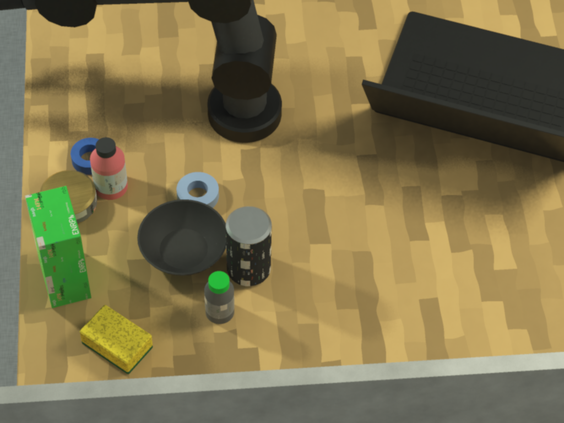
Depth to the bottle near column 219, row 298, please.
2.07 m

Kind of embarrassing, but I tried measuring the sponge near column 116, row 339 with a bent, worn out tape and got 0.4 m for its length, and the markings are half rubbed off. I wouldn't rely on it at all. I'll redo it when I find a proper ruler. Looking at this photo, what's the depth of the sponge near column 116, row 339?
2.07 m

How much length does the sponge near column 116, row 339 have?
0.09 m

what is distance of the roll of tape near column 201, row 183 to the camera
2.25 m

